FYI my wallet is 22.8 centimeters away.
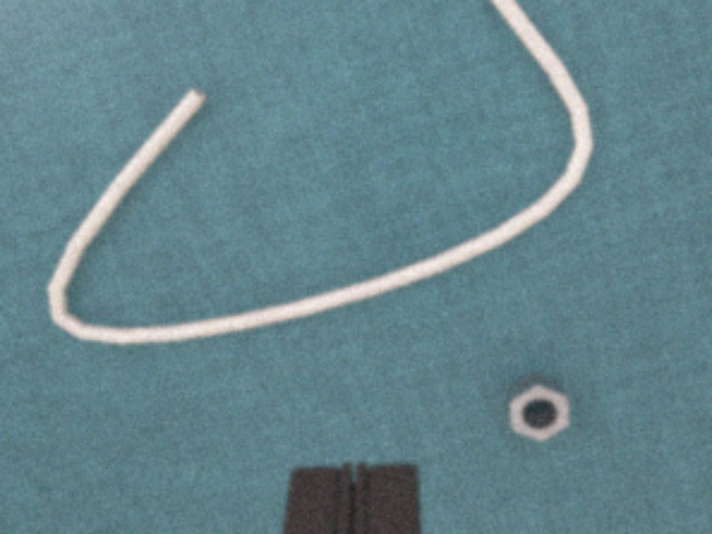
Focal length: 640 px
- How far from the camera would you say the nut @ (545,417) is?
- Seen from the camera, the nut @ (545,417) lies at a depth of 22.7 centimeters.
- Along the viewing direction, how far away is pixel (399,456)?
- The range from the camera to pixel (399,456) is 24.4 centimeters.
